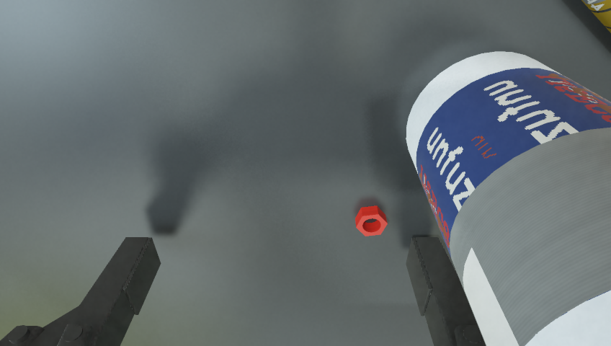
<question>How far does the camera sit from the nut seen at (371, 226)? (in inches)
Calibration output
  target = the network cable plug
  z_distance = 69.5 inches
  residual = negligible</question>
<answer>It's about 5.1 inches away.</answer>
